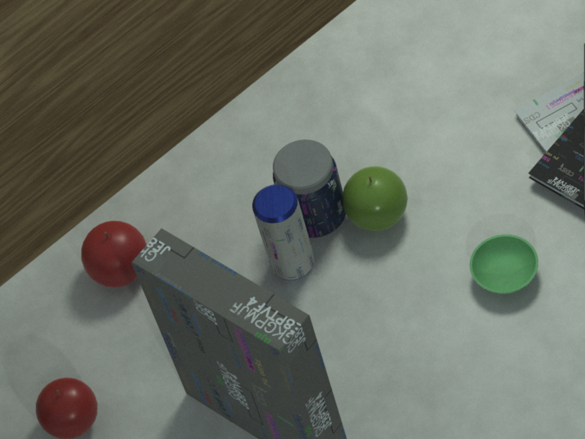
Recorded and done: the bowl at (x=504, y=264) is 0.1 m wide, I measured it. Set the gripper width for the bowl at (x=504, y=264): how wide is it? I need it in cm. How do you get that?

True span ≈ 10.0 cm, as given
So the width is 10.0 cm.
